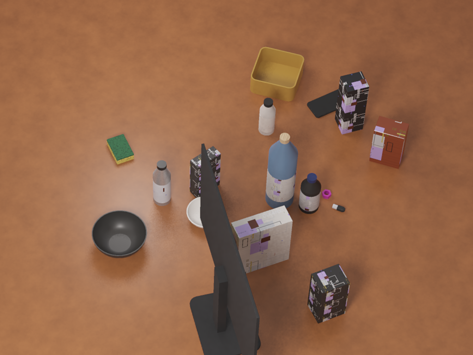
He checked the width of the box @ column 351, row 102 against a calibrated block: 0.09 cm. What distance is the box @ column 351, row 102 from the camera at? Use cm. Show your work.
0.09 cm can't be right, so I'll go by the picture.
True size ≈ 9.3 cm
Edge pixels: (337, 100), (366, 104)
Size in pixels = √((366 − 337)² + (104 − 100)²) = 29 px
Focal length ≈ 1560 px
Depth = focal length × true size ÷ size in pixels = 1560 × 9.3 ÷ 29 = 500.3 cm
